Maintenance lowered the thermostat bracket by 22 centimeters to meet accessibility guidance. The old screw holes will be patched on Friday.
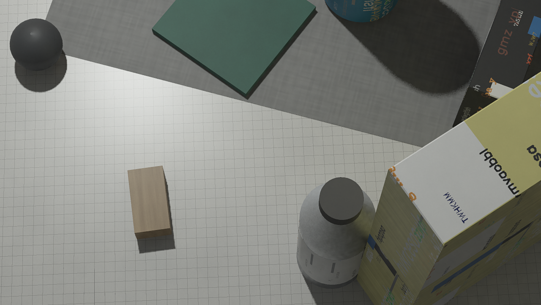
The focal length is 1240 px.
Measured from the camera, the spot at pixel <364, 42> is 104 centimeters away.
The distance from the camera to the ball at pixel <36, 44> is 99 centimeters.
